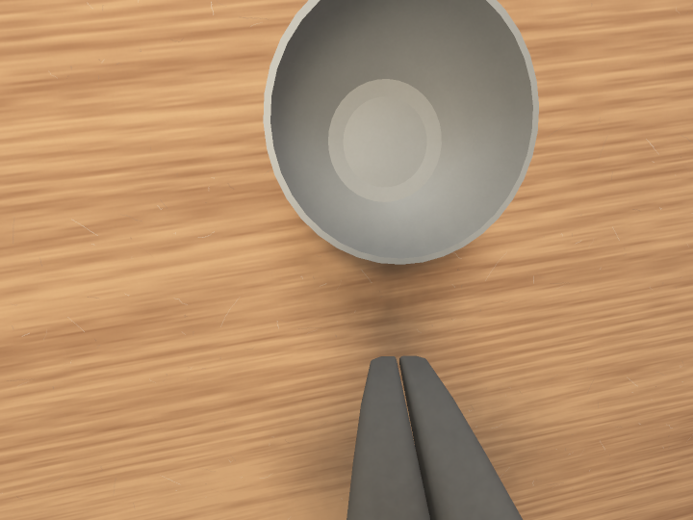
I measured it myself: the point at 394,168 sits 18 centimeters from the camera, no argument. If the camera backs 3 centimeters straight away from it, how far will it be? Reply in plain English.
That comes to 21 centimeters.
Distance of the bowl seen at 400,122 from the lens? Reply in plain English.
Depth: 17.5 centimeters.
